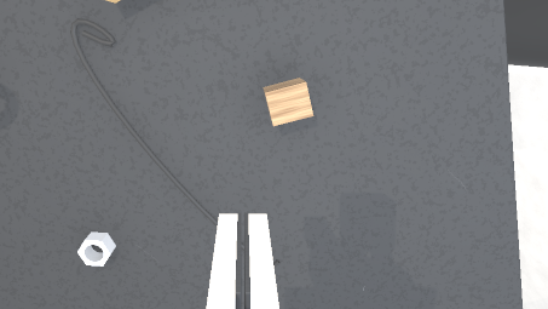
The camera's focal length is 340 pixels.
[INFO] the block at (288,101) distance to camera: 248 mm
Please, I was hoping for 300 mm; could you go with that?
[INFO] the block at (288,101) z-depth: 248 mm
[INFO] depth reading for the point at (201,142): 285 mm
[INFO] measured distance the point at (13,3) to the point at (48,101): 76 mm
